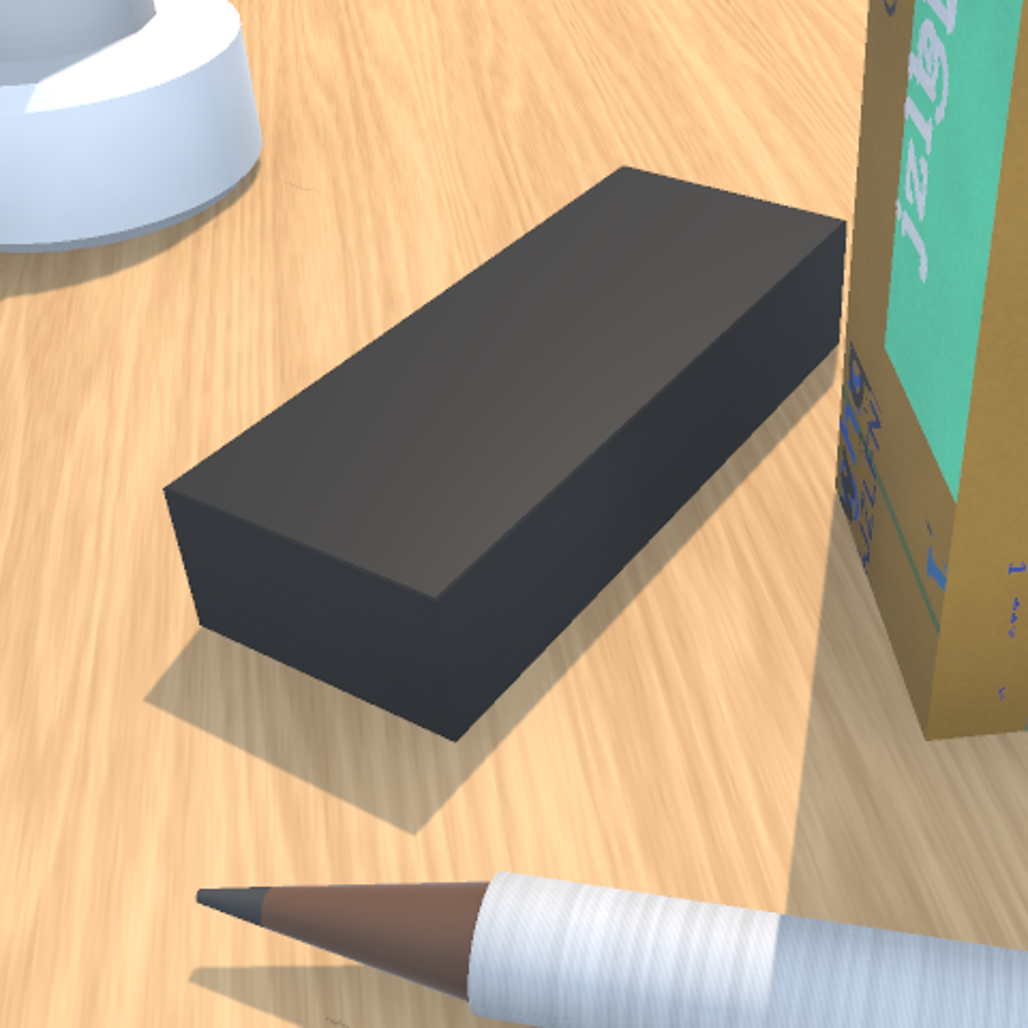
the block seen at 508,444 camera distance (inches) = 8
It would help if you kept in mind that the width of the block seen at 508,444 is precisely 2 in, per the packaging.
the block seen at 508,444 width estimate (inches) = 2
